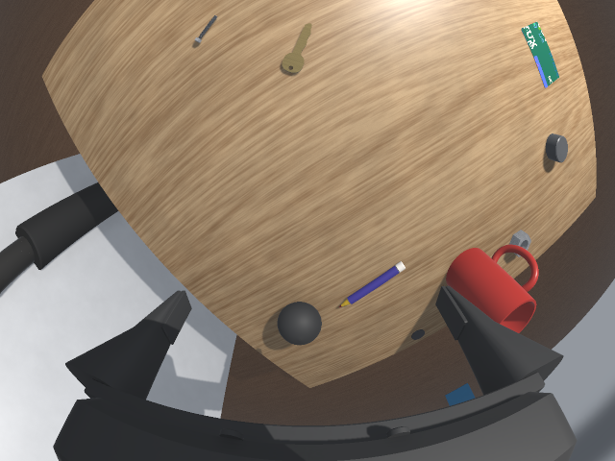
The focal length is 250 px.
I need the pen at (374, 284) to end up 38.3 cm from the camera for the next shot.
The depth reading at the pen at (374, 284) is 27.1 cm.
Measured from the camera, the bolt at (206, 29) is 15.4 cm away.
